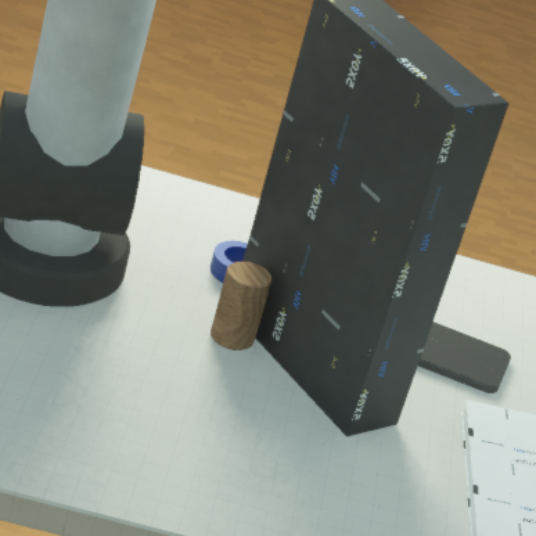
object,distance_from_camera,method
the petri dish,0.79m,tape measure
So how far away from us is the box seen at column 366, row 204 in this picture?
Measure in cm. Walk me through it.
Actual size ~ 32.0 cm
Edge pixels: (296, 381), (419, 29)
Size in pixels = sqrt((419 - 296)**2 + (381 - 29)**2) = 373 px
Focal length ~ 1720 px
Depth = focal length * actual size / size in pixels = 1720 * 32.0 / 373 = 147.6 cm
